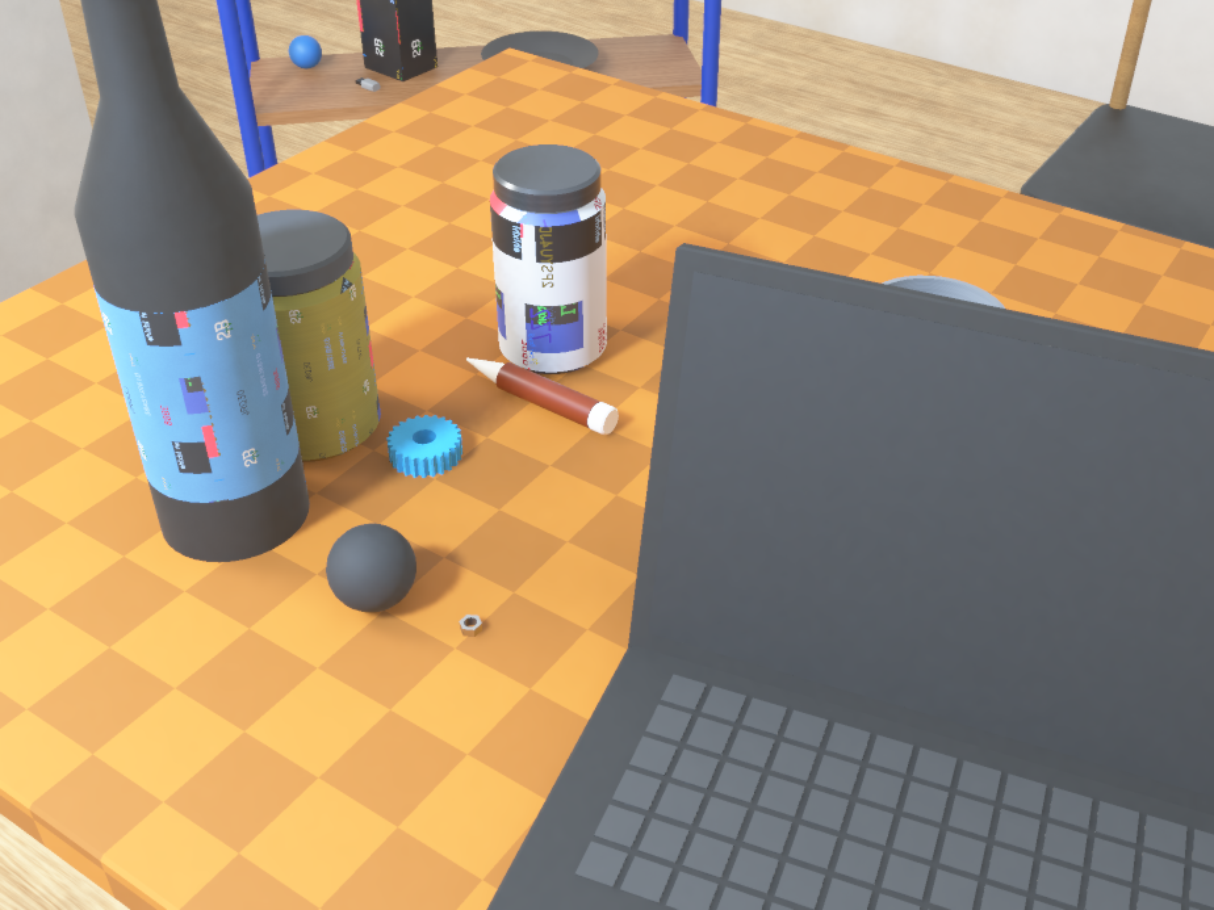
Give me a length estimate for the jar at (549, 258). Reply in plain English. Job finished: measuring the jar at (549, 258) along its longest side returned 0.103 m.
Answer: The overall length of the jar at (549, 258) works out to 0.103 m.
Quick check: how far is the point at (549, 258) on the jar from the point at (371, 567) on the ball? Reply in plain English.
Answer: A straight line from the point at (549, 258) on the jar to the point at (371, 567) on the ball would be 0.168 m long.
